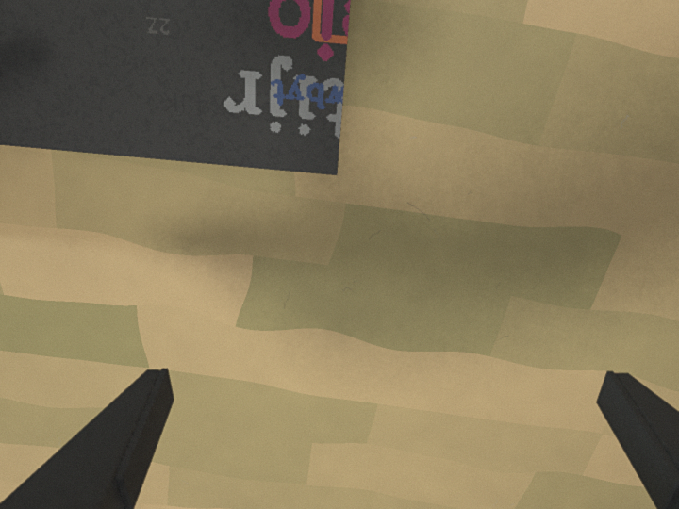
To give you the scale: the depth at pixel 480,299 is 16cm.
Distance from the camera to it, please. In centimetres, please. 16
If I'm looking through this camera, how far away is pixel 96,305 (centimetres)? 16.9
